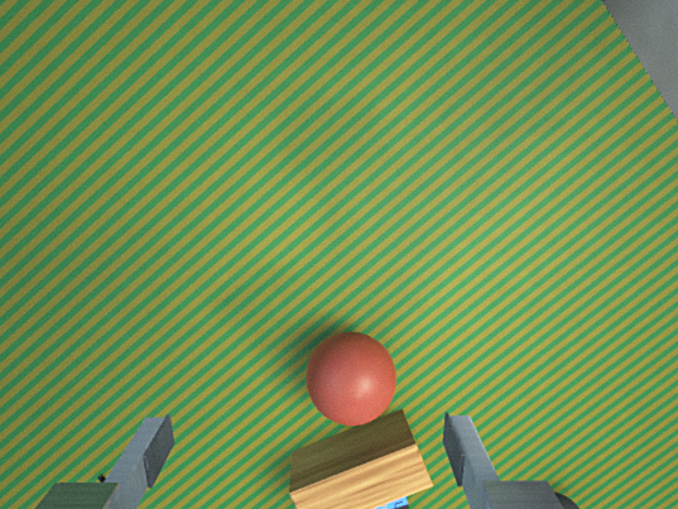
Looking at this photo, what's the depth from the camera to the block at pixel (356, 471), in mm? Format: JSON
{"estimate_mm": 265}

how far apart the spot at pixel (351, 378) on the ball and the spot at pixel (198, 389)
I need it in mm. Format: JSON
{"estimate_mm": 122}

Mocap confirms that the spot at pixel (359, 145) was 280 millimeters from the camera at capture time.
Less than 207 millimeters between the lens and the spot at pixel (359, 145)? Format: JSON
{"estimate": false}

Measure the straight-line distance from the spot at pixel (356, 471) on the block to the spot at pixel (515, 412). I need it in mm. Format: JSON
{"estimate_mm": 135}

